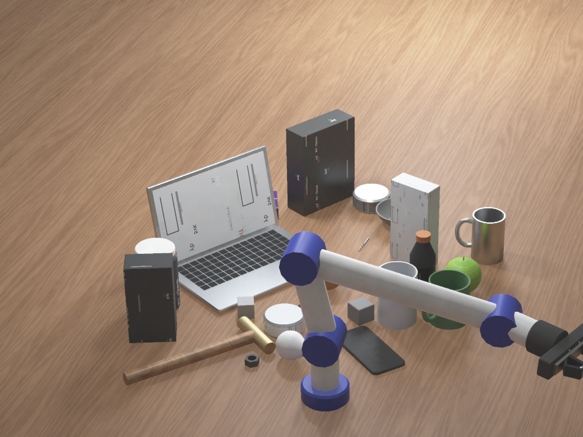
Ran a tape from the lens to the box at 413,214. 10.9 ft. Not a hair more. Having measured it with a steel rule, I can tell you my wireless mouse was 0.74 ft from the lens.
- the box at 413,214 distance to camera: 10.9 ft
